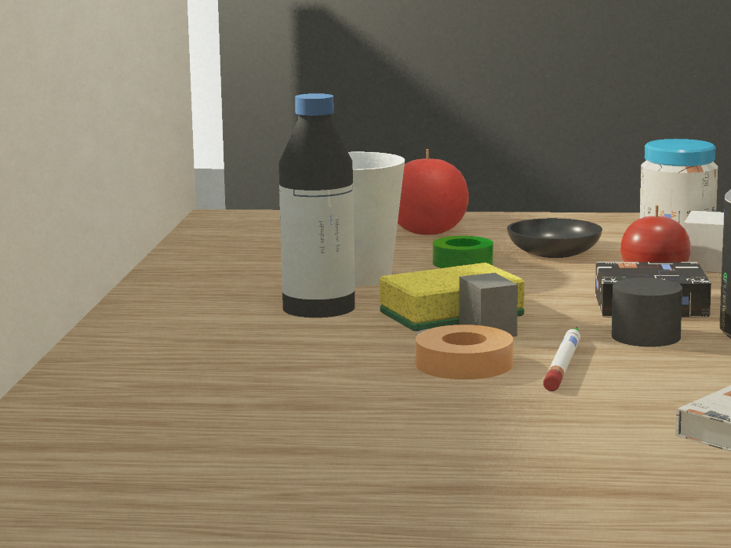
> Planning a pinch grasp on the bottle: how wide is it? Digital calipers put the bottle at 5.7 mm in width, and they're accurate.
About 5.7 centimeters, going by the photo. Is 5.7 mm a typo?
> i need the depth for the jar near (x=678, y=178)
138.3 centimeters
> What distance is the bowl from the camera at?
145.1 centimeters
